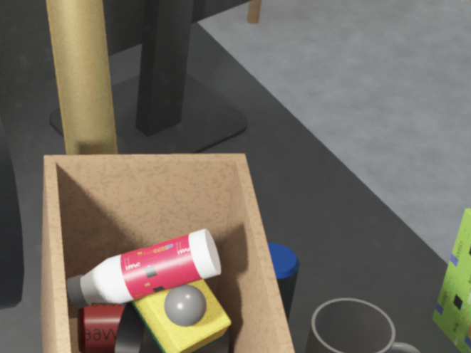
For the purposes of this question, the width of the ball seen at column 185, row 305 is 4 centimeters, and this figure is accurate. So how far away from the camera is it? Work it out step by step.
Actual size = 4.0 cm, as given
Endpoints: (165, 313), (205, 299)
Size in pixels = sqrt((205 - 165)**2 + (313 - 299)**2) = 42 px
Focal length ~ 1320 px
Distance = focal length * actual size / size in pixels = 1320 * 4.0 / 42 = 125.7 cm
